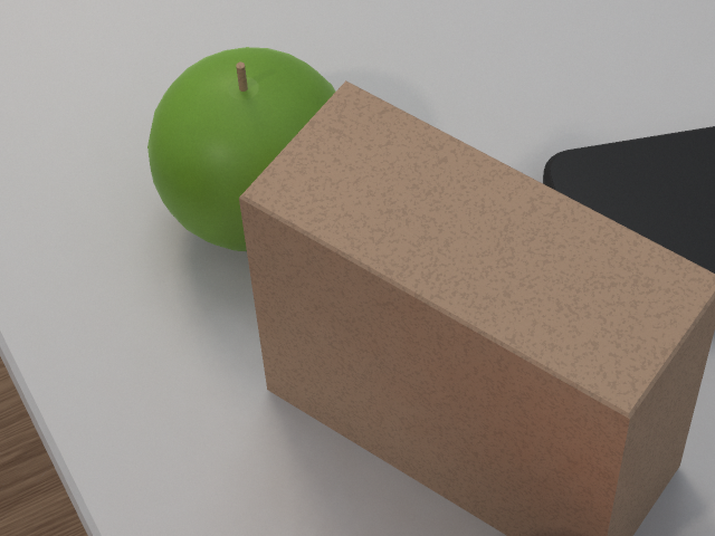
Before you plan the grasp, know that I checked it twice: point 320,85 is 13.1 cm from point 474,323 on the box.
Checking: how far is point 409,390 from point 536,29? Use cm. 18.3 cm
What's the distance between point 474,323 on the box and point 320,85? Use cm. 13.1 cm
